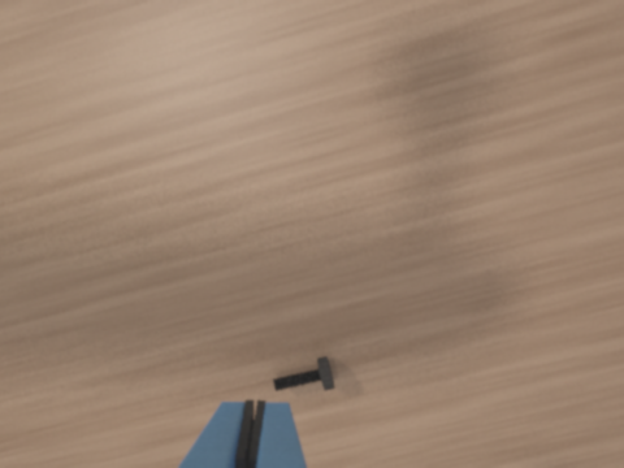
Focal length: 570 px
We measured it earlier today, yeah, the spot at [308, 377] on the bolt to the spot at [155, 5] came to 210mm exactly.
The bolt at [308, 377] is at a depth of 319mm.
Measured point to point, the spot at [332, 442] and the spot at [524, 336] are 128mm apart.
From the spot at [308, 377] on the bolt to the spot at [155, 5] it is 210mm.
